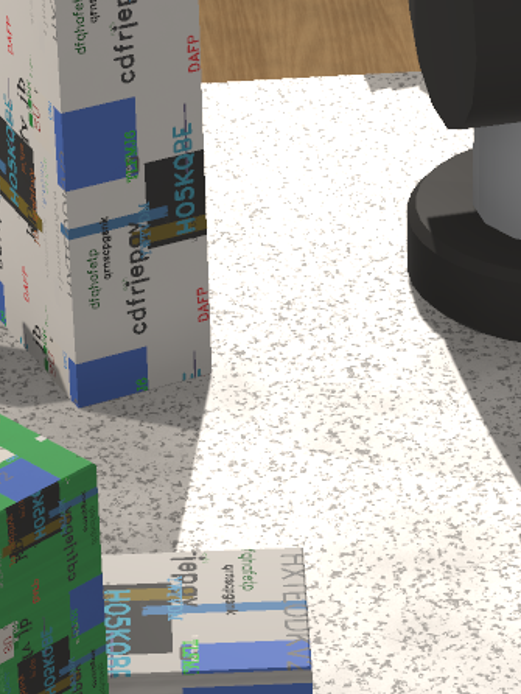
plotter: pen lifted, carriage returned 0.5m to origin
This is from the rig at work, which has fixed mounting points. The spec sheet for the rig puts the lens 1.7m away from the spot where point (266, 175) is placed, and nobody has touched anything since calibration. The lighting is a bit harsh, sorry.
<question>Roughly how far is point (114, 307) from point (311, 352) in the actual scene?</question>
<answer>0.1m</answer>
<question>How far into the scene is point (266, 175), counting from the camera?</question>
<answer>1.7m</answer>
